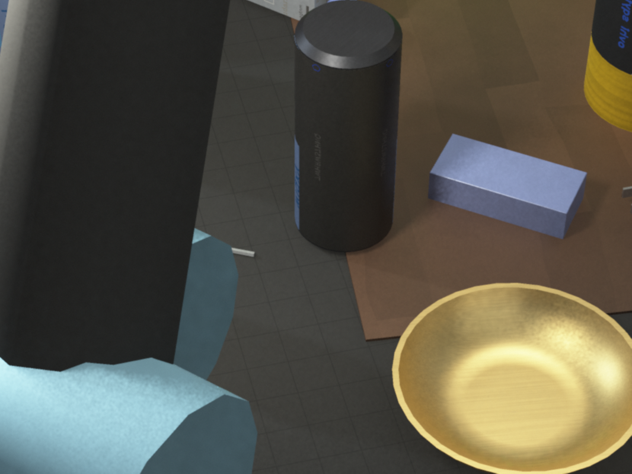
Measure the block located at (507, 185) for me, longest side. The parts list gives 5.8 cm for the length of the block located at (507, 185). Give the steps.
Actual size = 5.8 cm (your figure)
There's nothing to calculate: the length is 5.8 cm.
